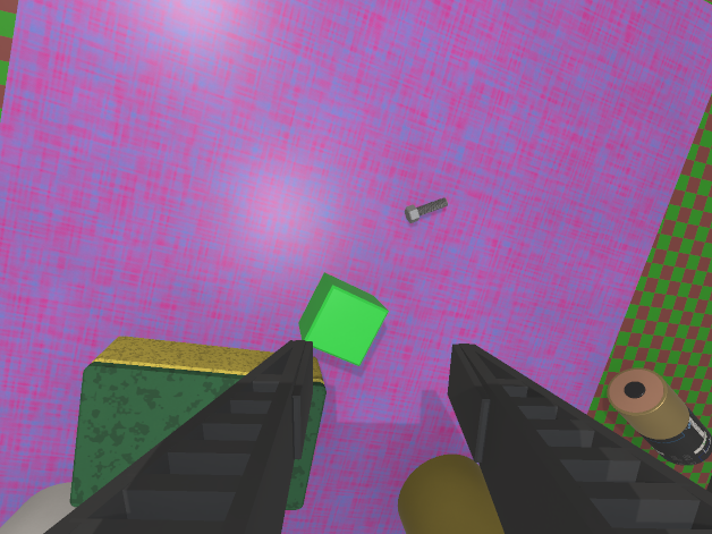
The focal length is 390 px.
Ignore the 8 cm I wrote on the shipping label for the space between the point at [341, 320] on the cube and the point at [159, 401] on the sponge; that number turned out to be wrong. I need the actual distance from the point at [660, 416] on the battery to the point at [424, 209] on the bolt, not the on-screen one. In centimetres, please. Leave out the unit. 18.7
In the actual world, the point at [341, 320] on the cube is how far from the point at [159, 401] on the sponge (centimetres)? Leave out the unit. 8.3
